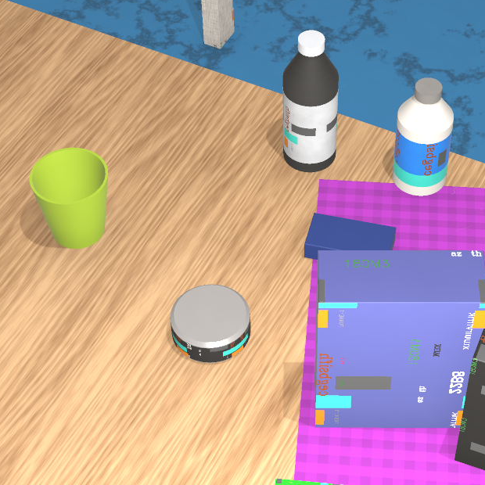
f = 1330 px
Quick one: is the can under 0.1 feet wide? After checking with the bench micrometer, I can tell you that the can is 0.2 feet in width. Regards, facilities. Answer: no
